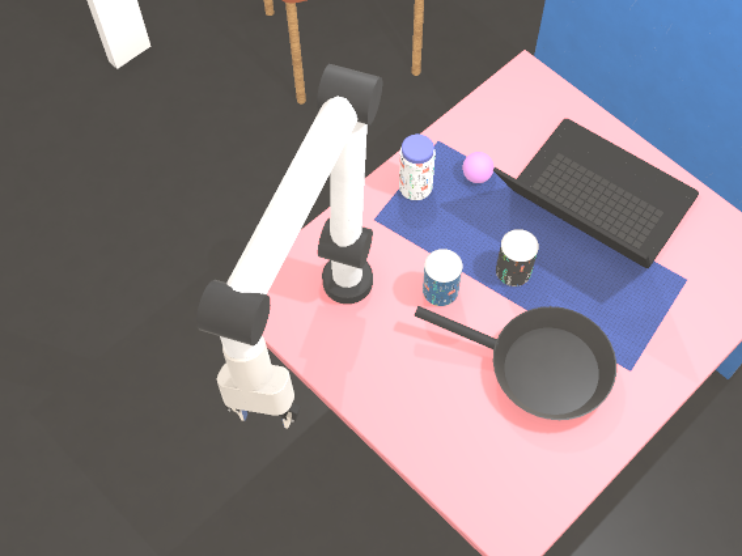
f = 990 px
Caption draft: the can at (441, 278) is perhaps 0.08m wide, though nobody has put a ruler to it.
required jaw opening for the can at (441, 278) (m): 0.07
